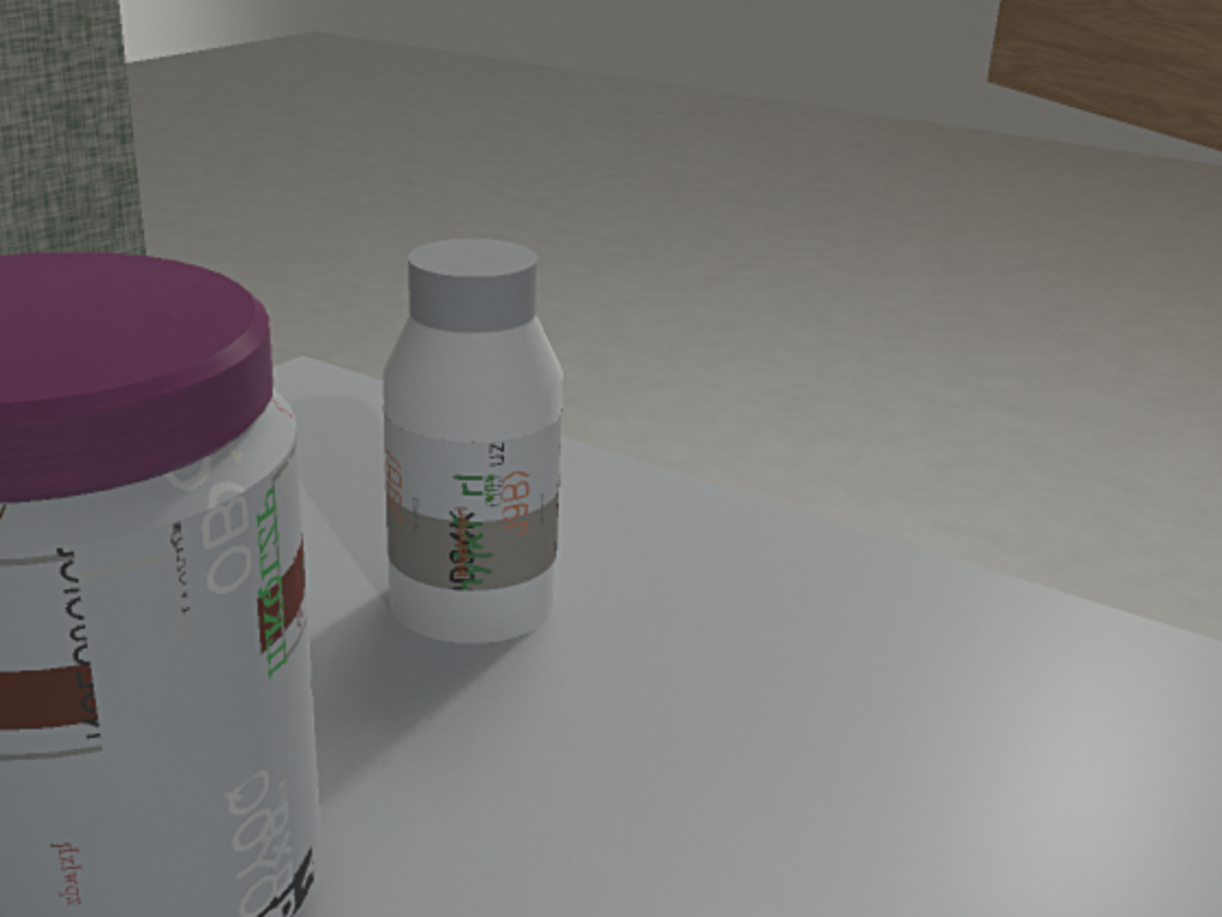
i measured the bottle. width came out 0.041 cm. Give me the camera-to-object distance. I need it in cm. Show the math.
0.041 cm can't be right, so I'll go by the picture.
Actual size: about 4.1 cm
Edge pixels: (385, 441), (559, 441)
Size in the image = 559 - 385 = 174 px
Focal length: about 1470 px
Distance from the camera = focal length * actual size / size in the image = 1470 * 4.1 / 174 = 34.6 cm
